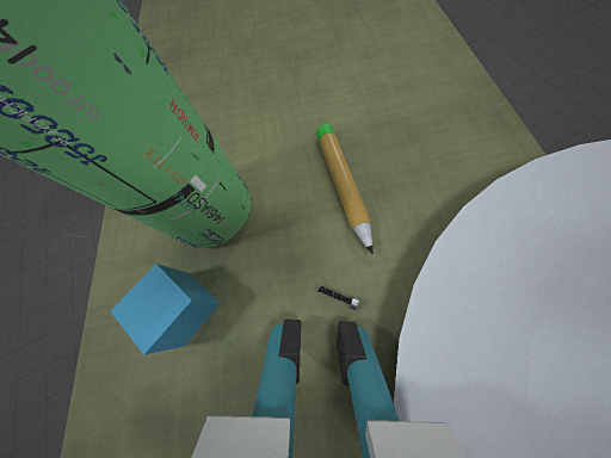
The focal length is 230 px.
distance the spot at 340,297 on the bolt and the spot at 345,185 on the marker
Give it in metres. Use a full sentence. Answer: Going straight from the spot at 340,297 on the bolt to the spot at 345,185 on the marker covers 0.062 m.
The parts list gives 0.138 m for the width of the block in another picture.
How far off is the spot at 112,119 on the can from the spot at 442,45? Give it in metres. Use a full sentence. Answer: The 3D distance between the spot at 112,119 on the can and the spot at 442,45 comes to 0.229 m.
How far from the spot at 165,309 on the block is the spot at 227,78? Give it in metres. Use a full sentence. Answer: The 3D distance between the spot at 165,309 on the block and the spot at 227,78 comes to 0.191 m.
